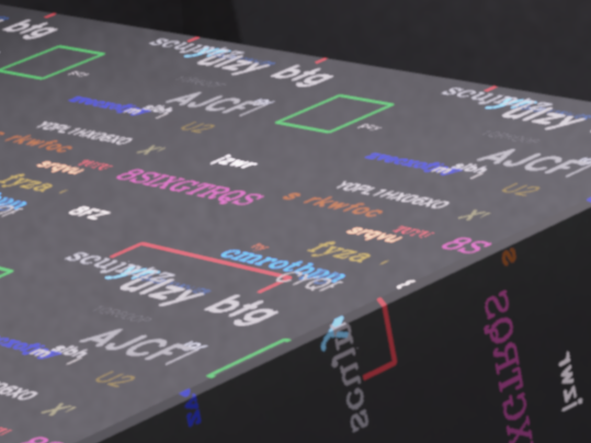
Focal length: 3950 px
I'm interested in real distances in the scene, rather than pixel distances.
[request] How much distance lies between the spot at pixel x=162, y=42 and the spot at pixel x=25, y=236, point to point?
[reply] 8.2 cm
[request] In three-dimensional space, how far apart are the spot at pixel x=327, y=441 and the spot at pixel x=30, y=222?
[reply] 7.2 cm
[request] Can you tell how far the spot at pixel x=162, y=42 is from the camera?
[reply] 59.1 cm
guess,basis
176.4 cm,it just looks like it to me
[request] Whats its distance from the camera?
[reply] 59.1 cm
